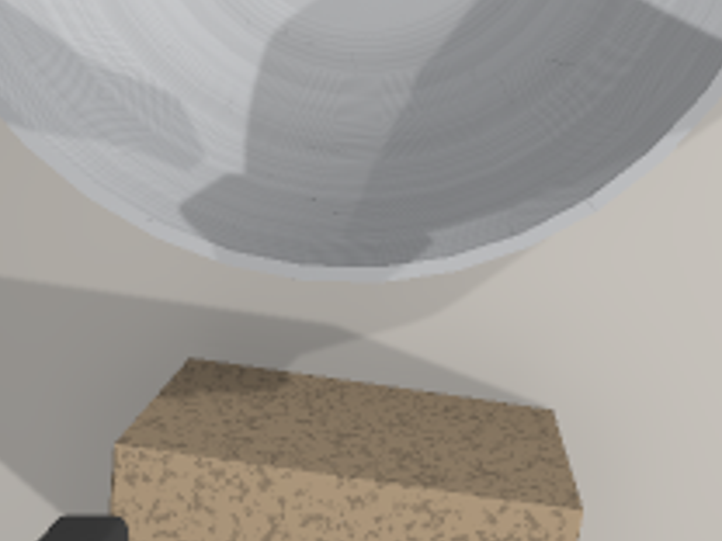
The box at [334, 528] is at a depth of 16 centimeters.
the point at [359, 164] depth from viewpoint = 18.2 centimeters.
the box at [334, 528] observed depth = 16 centimeters.
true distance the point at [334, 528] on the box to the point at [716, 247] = 9.1 centimeters.
